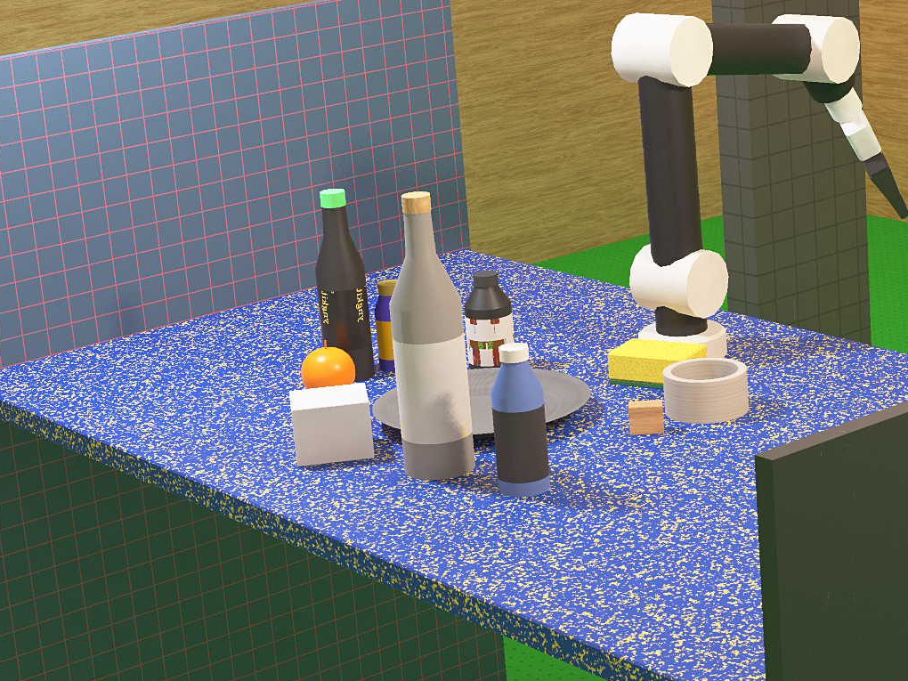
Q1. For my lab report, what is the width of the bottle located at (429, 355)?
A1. 0.07 m

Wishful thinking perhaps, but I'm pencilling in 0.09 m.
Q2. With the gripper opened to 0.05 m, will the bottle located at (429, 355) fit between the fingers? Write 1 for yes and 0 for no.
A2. 0

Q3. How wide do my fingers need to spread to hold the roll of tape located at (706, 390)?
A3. 0.09 m

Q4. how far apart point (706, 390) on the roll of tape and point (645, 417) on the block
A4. 0.08 m

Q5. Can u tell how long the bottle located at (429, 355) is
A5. 0.31 m

